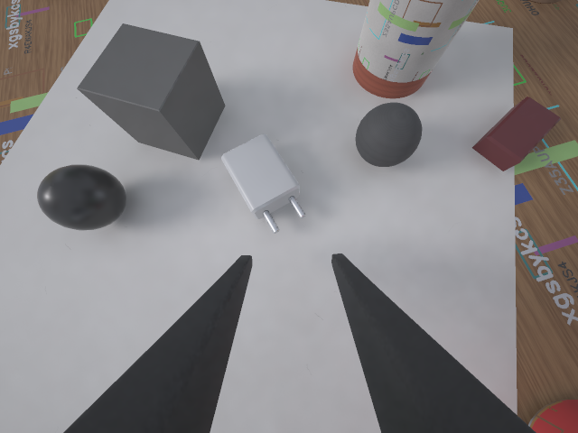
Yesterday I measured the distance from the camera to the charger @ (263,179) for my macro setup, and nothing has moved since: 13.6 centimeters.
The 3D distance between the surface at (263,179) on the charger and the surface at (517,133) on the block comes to 16.9 centimeters.
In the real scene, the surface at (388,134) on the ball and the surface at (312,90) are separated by 8.4 centimeters, point to point.
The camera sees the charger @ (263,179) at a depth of 13.6 centimeters.
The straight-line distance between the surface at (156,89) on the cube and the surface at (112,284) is 12 centimeters.
